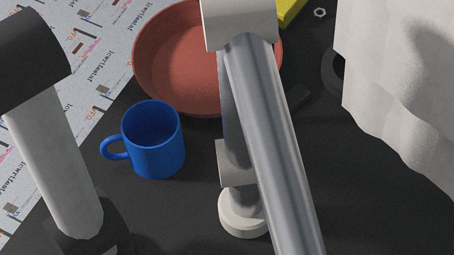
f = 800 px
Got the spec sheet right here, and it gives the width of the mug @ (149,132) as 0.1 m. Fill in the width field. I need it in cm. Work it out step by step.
Real span = 10.0 cm (from the question)
There's nothing to calculate: the width is 10.0 cm.
